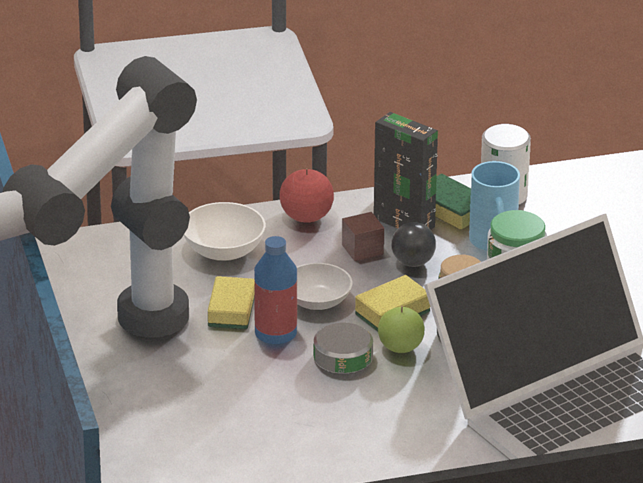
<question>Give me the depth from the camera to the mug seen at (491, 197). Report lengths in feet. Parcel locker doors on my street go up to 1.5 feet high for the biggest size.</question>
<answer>15</answer>
